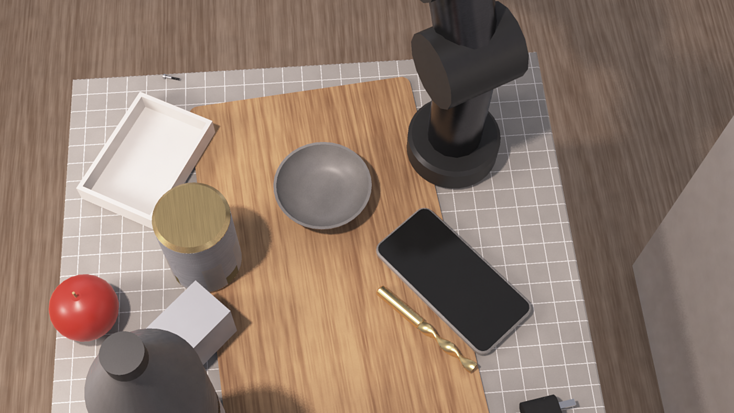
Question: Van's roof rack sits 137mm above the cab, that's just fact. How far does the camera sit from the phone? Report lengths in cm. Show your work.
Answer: True size ≈ 15.9 cm
Endpoints: (399, 226), (508, 333)
Size in pixels = sqrt((508 - 399)^2 + (333 - 226)^2) = 153 px
Focal length ≈ 960 px
Depth = focal length * true size / size in pixels = 960 * 15.9 / 153 = 99.8 cm
